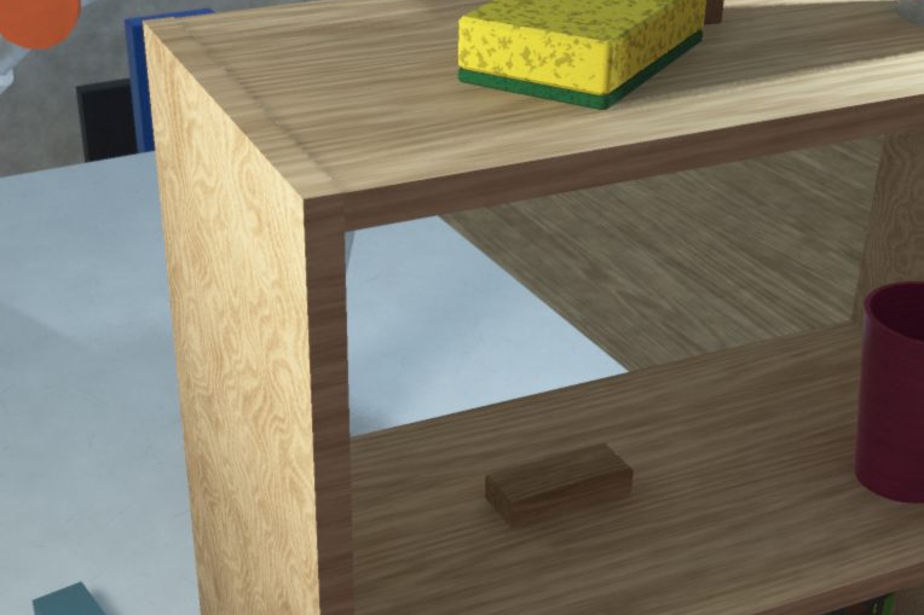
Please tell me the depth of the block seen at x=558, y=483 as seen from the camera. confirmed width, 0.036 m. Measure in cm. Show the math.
Real span: about 3.6 cm, as given
Opposite edges: (551, 456), (566, 510)
Span in pixels = sqrt((566 - 551)^2 + (510 - 456)^2) = 56 px
Focal length: about 1390 px
Depth = focal length * real span / span in pixels = 1390 * 3.6 / 56 = 89.4 cm
